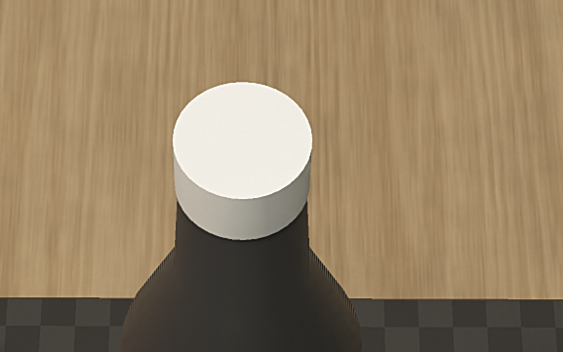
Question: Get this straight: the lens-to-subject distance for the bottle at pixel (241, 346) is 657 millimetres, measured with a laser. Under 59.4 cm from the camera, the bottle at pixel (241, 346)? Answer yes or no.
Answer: no

